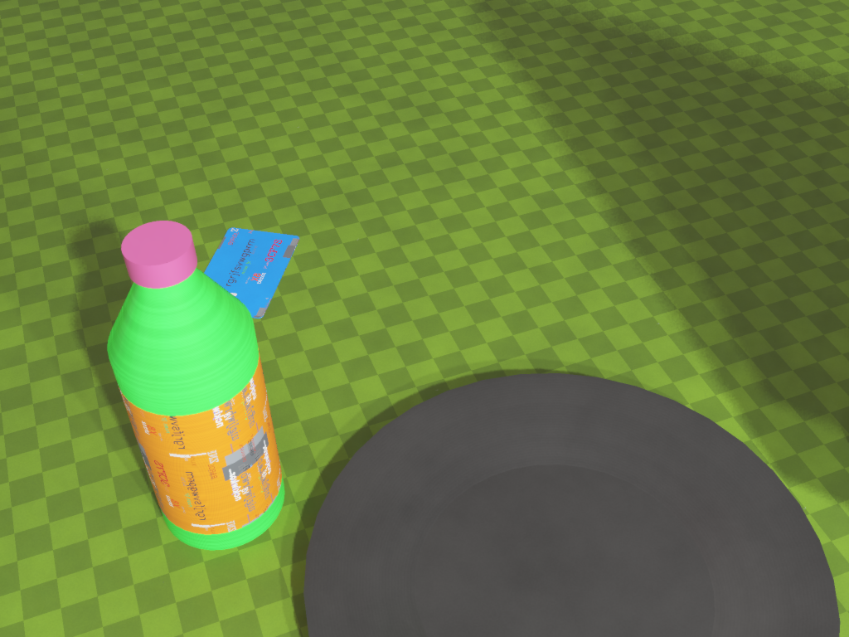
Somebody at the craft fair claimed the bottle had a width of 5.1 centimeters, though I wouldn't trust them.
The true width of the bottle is 6.5 centimeters.
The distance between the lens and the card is 69.7 centimeters.
